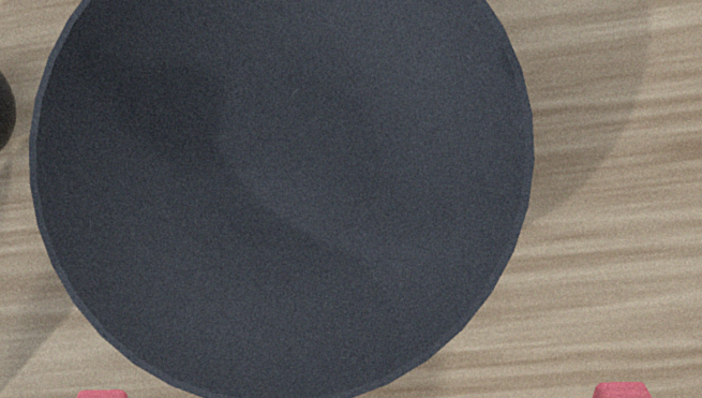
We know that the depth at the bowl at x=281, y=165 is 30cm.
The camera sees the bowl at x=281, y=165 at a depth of 30cm.
